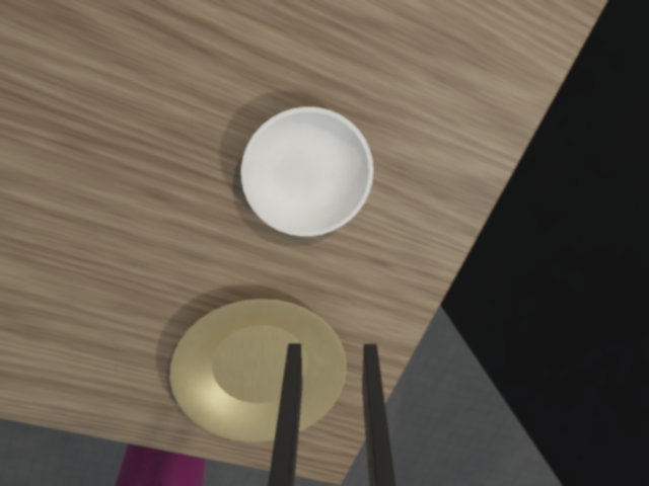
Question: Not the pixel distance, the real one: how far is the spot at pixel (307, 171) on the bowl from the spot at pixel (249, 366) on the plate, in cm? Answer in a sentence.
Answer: I get 17.9 centimetres.

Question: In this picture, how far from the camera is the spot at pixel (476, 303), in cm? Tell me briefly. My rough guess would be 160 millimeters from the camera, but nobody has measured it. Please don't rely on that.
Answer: About 98.9 centimetres from the camera.

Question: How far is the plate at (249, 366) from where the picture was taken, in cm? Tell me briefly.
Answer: 42.4 centimetres from the camera.

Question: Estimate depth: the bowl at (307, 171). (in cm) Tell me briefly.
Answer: Maybe 36.3 centimetres.

